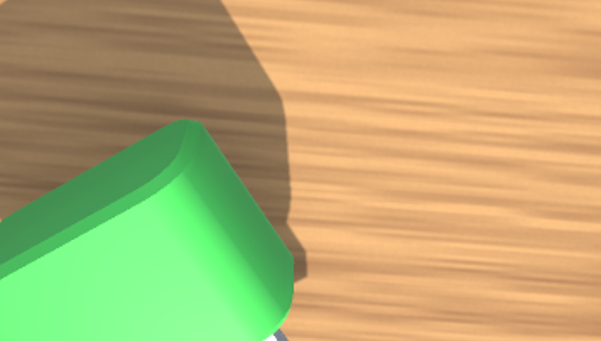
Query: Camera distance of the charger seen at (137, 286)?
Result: ~11.5 cm
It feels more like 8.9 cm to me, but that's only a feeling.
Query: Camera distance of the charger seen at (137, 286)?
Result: ~11.5 cm
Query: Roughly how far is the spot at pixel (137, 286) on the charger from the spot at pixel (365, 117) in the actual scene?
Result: ~4.4 cm
